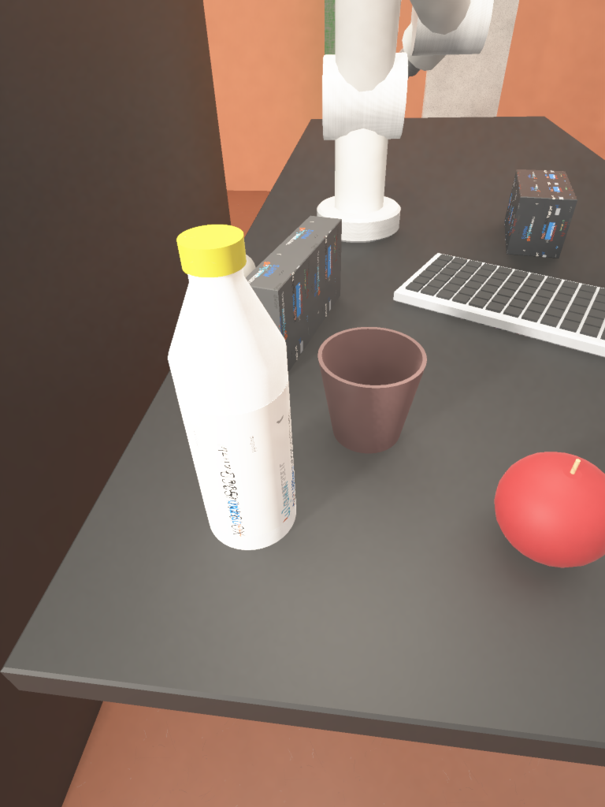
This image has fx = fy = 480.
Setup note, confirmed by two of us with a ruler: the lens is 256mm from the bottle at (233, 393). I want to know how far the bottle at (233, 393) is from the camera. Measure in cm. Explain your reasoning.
Depth ≈ 25.6 cm (as stated)
Answer: 25.6 cm
